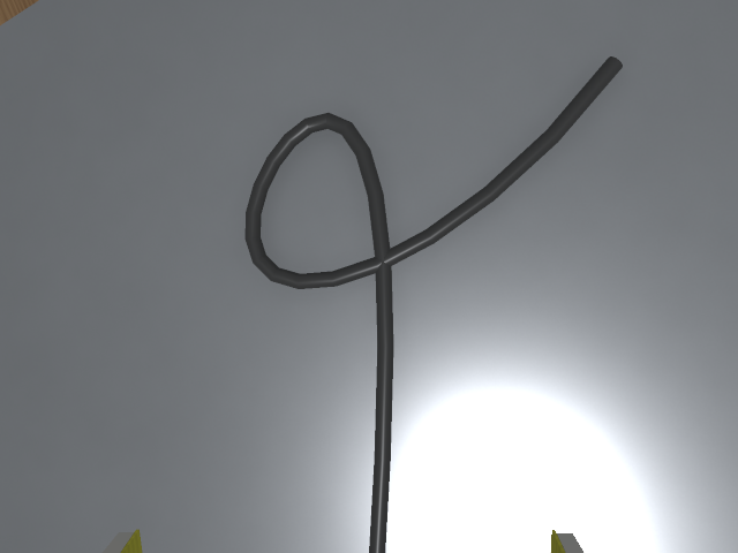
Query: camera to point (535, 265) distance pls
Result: 0.205 meters
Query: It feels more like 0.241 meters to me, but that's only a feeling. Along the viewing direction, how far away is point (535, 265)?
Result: 0.205 meters
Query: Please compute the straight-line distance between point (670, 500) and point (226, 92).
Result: 0.249 meters
